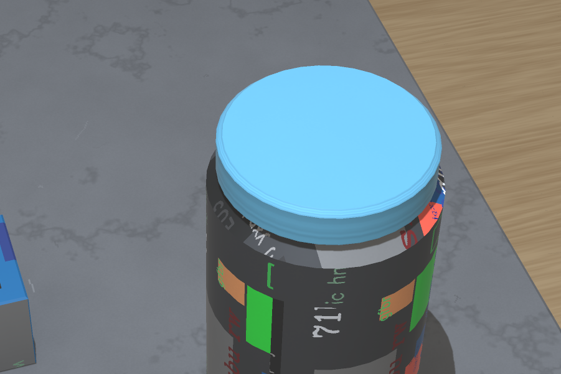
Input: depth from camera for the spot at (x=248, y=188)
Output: ~44.5 cm
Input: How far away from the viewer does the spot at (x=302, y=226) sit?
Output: ~44.2 cm
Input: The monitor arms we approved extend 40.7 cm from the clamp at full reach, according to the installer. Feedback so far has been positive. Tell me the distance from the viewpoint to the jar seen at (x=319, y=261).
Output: ~44.8 cm
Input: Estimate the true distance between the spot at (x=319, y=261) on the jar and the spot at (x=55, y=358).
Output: ~18 cm
